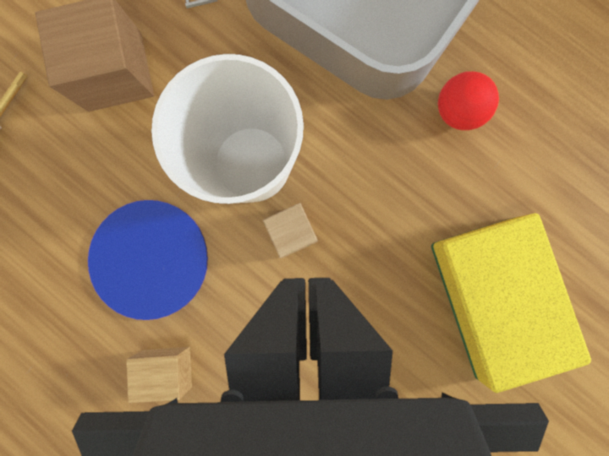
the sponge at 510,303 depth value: 282 mm
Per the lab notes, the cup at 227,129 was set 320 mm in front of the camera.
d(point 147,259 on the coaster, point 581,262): 319 mm
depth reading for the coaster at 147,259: 325 mm
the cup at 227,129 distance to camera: 320 mm
